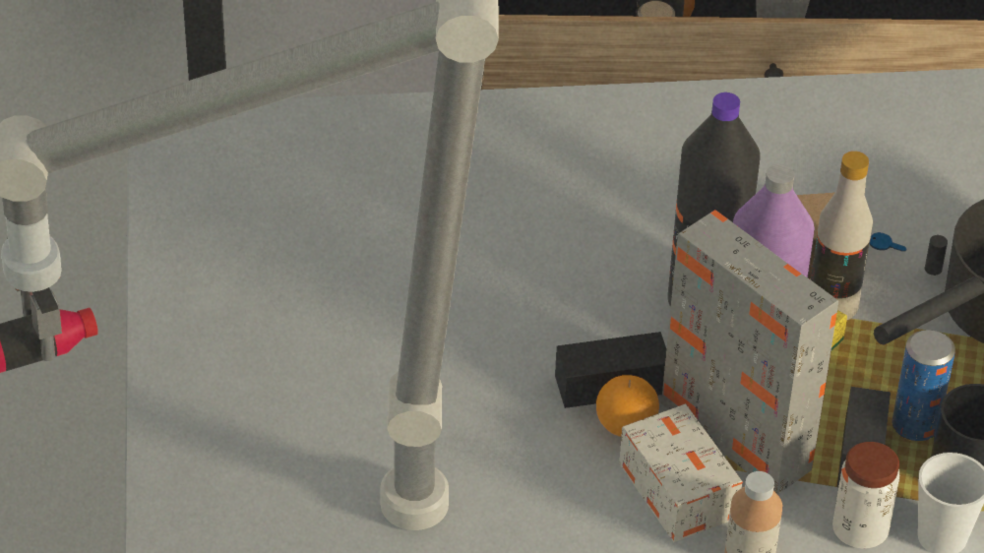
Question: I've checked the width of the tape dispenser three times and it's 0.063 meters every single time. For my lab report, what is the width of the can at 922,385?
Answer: 0.05 meters

